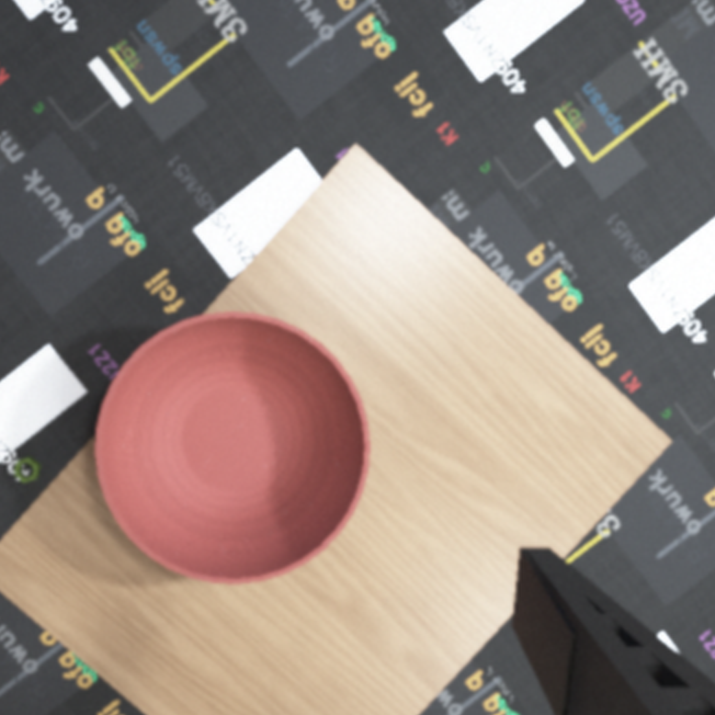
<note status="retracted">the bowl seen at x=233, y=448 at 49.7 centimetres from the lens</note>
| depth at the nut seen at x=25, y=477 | 43.7 centimetres |
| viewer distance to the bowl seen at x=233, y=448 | 45.5 centimetres |
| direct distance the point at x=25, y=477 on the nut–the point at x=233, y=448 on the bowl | 12.2 centimetres |
